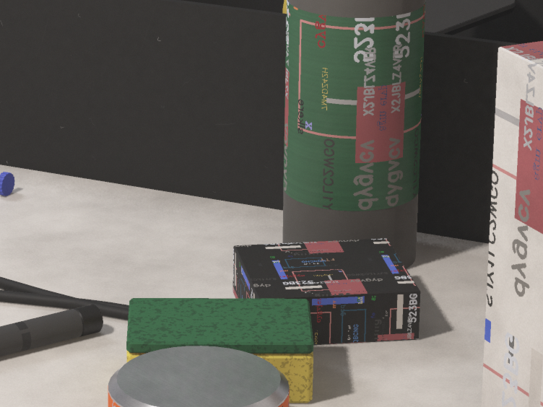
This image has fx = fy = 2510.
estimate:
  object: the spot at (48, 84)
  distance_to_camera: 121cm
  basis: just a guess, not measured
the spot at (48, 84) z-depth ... 154cm
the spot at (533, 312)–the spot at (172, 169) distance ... 40cm
